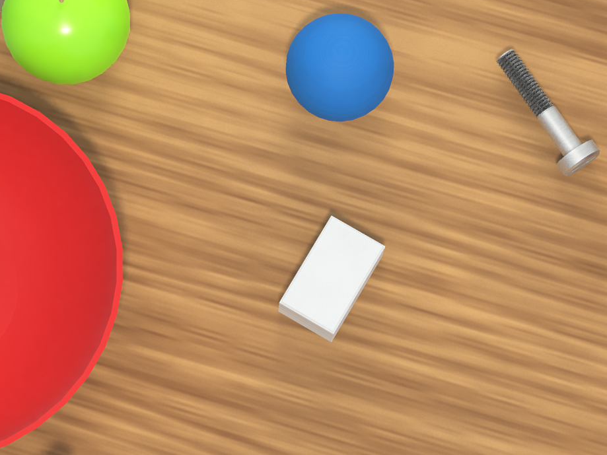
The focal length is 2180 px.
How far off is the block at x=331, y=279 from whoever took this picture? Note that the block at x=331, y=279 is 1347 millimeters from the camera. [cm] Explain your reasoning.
Depth = 134.7 cm, as given
Answer: 134.7 cm
